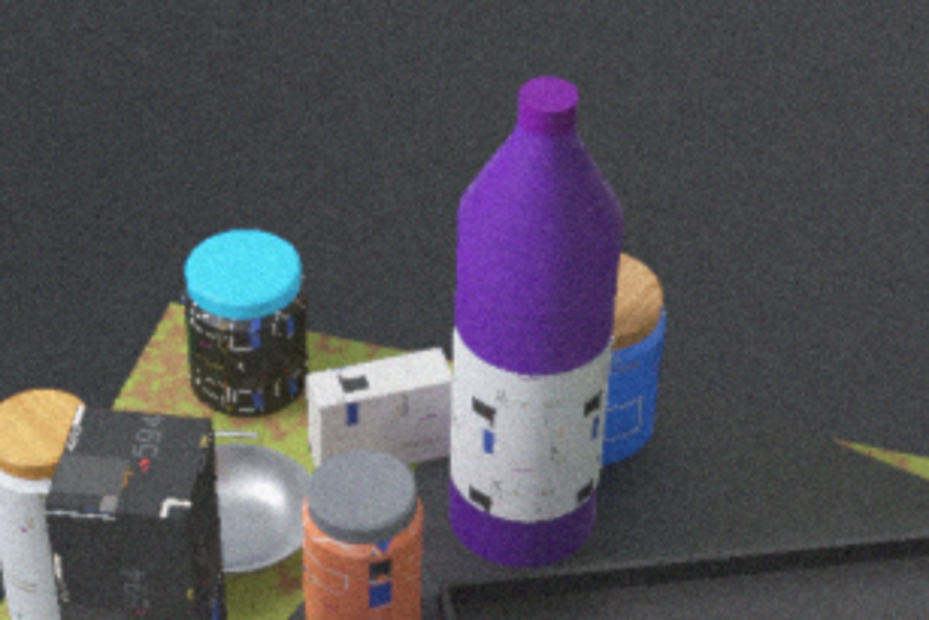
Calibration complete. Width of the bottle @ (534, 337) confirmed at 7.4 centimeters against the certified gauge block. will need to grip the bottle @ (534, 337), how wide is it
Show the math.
Physical span = 7.4 cm (your figure)
There's nothing to calculate: the width is 7.4 cm.
